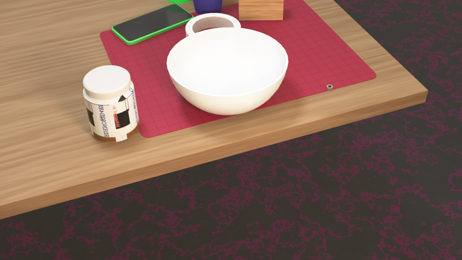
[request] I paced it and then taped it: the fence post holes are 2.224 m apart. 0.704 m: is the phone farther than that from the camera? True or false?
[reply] true
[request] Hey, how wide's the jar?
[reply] About 0.07 m.
